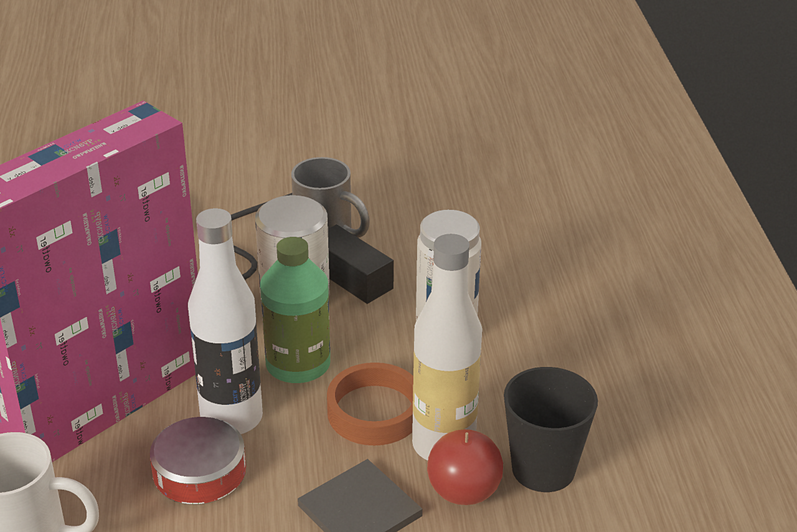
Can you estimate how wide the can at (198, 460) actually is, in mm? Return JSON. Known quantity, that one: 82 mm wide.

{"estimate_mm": 82}

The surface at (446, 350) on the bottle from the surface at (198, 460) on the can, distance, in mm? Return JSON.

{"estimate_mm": 242}

